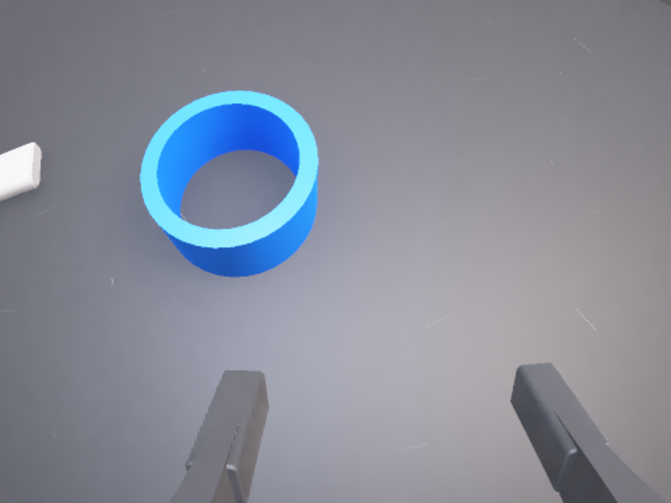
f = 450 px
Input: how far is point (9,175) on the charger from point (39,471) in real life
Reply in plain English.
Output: Just about 19.4cm.
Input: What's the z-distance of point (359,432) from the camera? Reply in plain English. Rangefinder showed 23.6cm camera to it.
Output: 23.6cm from the camera.
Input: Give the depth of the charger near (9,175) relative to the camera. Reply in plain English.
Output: It's 26.5cm away.
